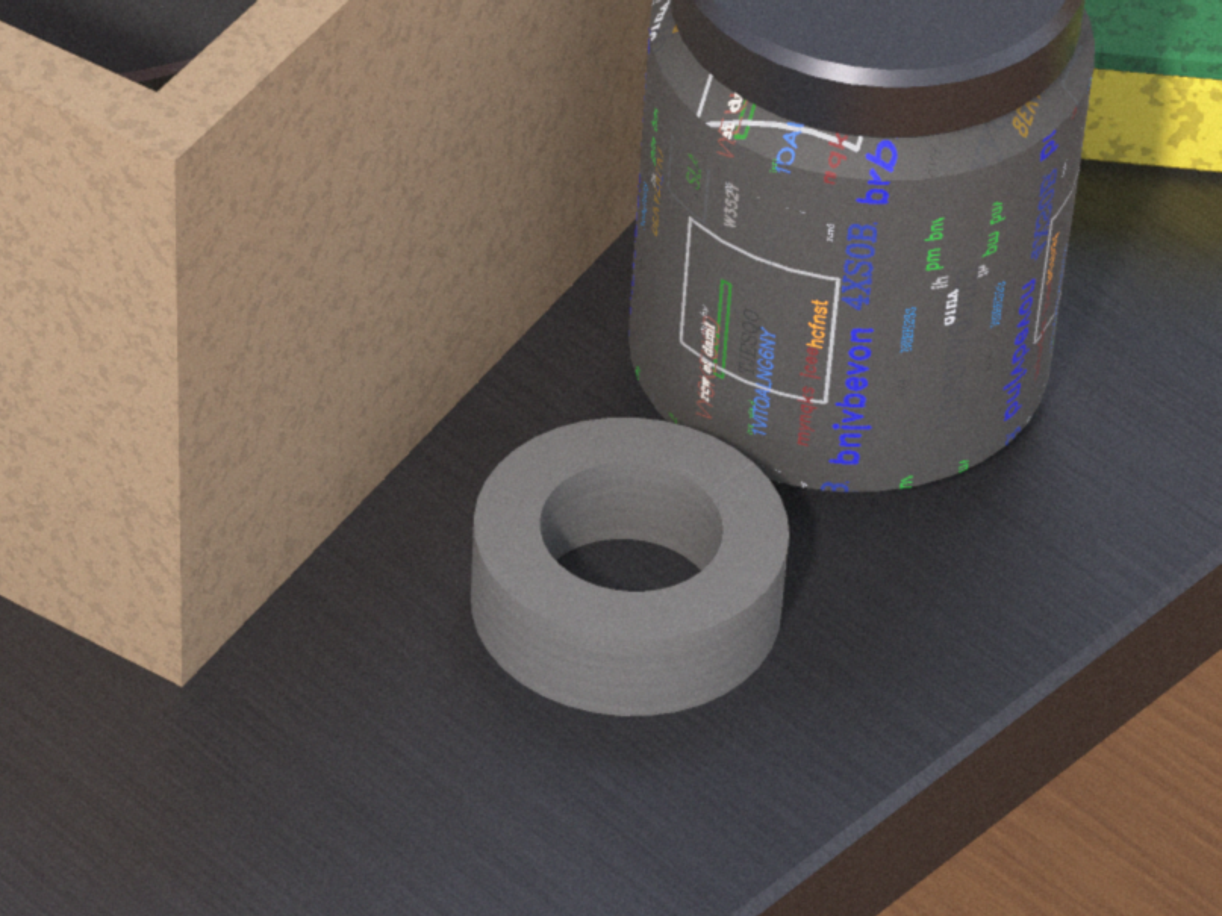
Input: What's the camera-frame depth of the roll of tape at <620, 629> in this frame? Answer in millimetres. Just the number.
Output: 906
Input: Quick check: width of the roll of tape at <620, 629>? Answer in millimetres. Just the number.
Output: 54
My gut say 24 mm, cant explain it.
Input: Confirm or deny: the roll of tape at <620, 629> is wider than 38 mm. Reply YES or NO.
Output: YES
